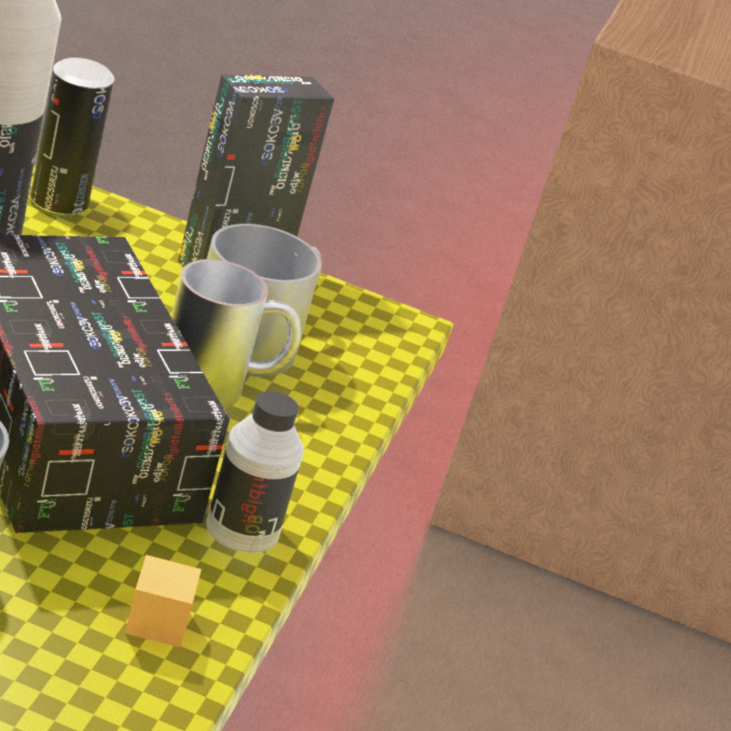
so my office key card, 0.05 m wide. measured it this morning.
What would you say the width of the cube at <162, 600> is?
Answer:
About 0.04 m across.
